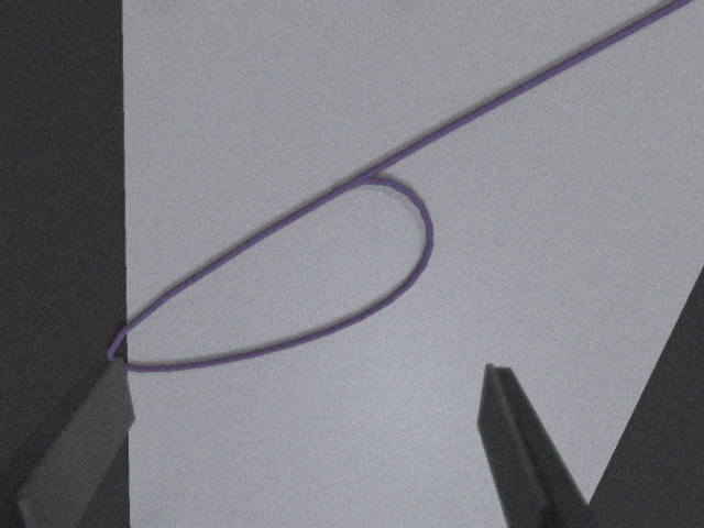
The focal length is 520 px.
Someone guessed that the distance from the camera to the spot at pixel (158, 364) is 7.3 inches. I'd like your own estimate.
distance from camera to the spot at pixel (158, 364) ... 9.8 inches
